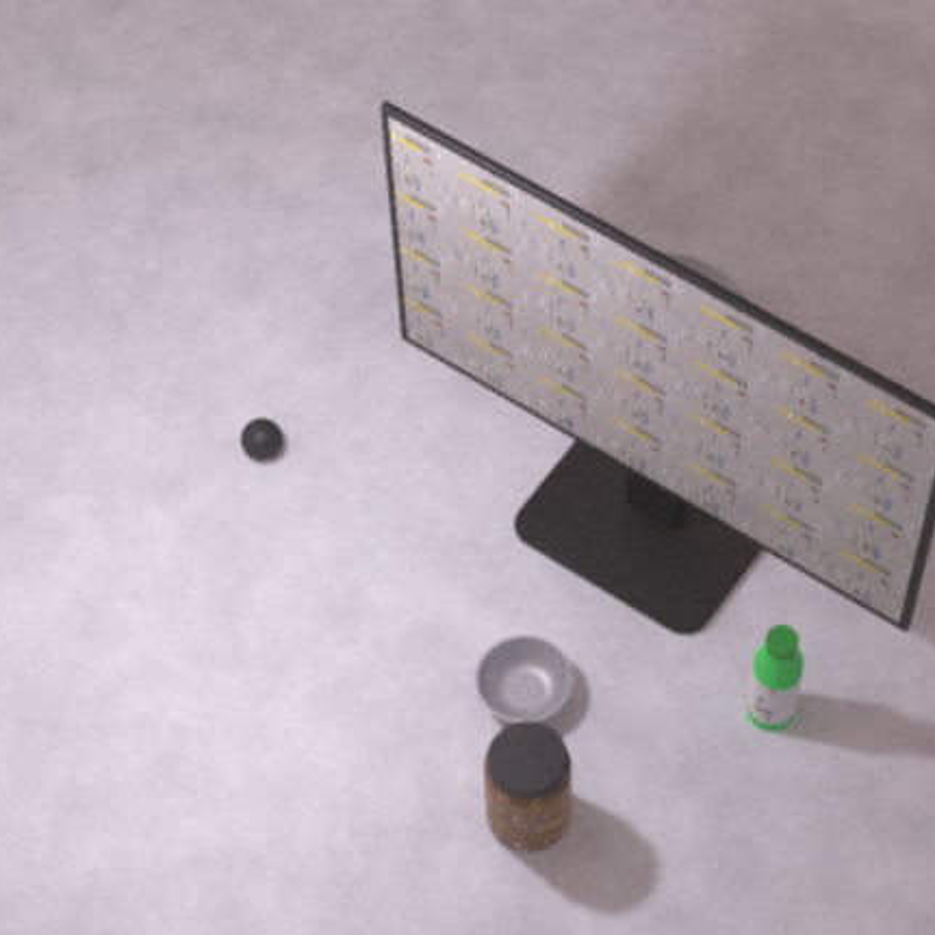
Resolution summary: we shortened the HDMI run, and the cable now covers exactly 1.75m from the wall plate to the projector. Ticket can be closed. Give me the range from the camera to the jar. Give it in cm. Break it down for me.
Real size ≈ 7.7 cm
Edge pixels: (484, 787), (571, 787)
Size in pixels = 571 - 484 = 87 px
Focal length ≈ 2600 px
Distance from the camera = focal length * real size / size in pixels = 2600 * 7.7 / 87 = 230.1 cm
